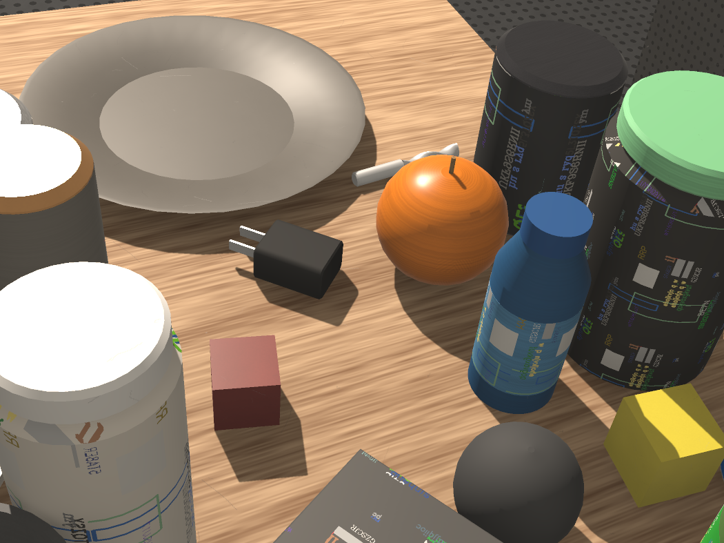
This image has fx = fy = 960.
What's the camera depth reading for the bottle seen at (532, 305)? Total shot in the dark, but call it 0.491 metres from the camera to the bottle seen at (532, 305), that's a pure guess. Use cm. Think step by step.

True size ≈ 4.4 cm
Opposite edges: (488, 287), (579, 317)
Size in the image = √((579 − 488)² + (317 − 287)²) = 96 px
Distance = focal length × true size ÷ size in the image = 960 × 4.4 ÷ 96 = 44.0 cm
